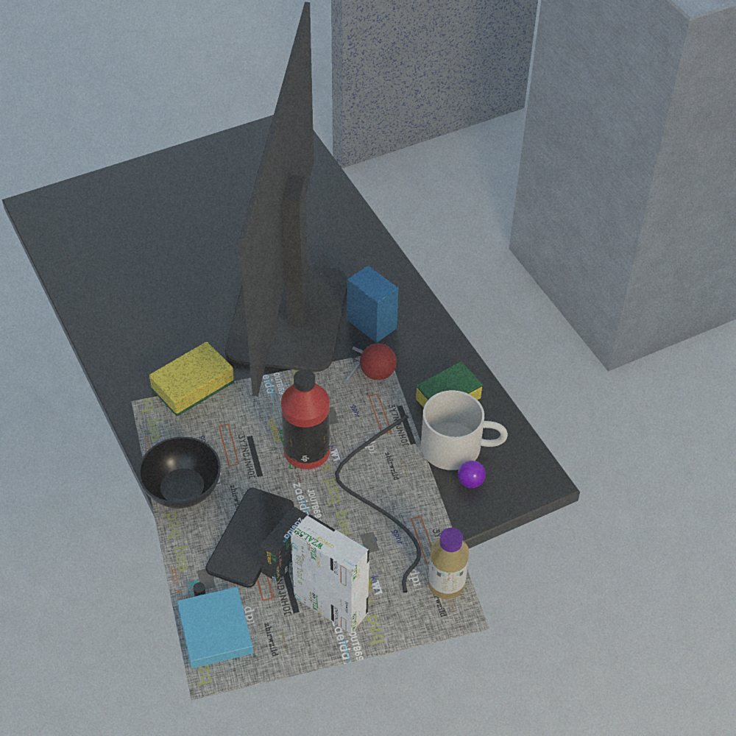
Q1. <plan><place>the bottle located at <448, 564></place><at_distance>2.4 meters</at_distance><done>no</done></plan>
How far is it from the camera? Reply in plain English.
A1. The camera is 1.78 meters from the bottle located at <448, 564>.

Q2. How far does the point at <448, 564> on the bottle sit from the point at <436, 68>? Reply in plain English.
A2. Close to 2.12 meters.

